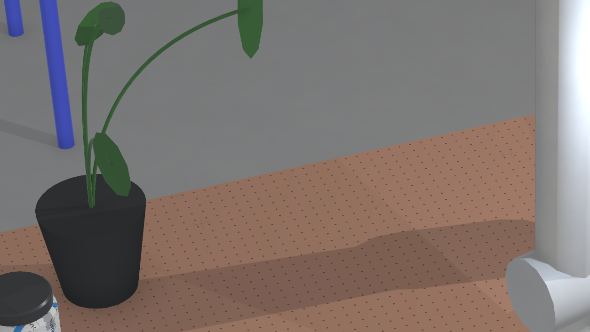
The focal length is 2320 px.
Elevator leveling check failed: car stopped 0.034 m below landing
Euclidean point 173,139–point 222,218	1.35 m
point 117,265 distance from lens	2.31 m
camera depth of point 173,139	3.79 m
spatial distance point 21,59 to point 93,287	1.76 m
